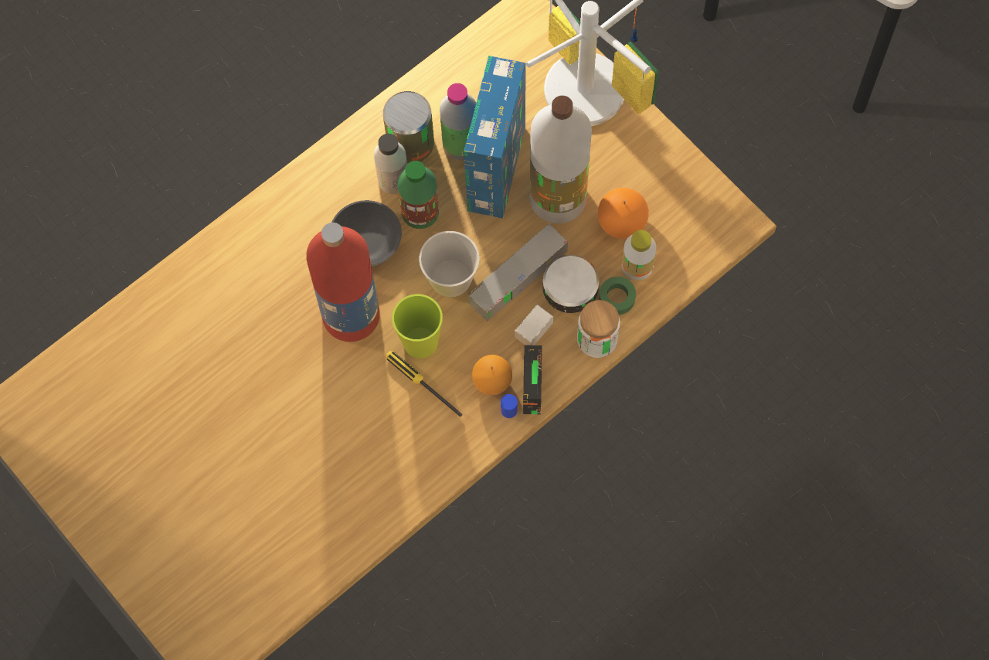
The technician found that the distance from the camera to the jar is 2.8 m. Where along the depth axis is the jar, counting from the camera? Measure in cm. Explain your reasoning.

Distance from the camera = 280.0 cm (as stated)
No estimate is needed, so the answer is 280.0 cm.
